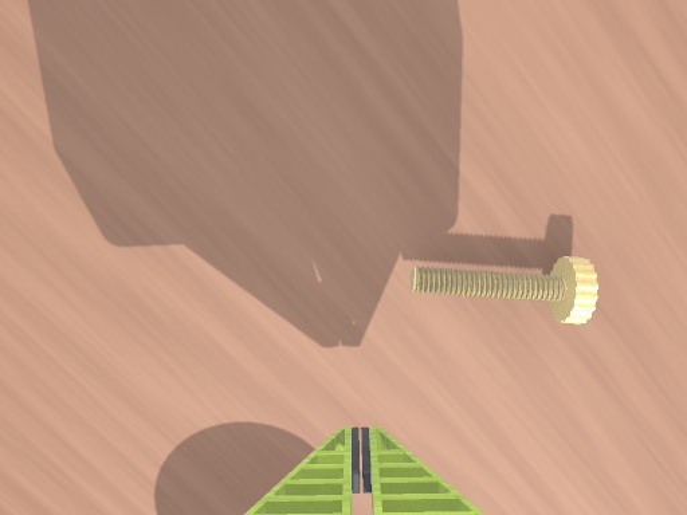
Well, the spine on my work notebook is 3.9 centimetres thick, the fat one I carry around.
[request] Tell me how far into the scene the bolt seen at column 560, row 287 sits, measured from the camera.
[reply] 15.1 centimetres
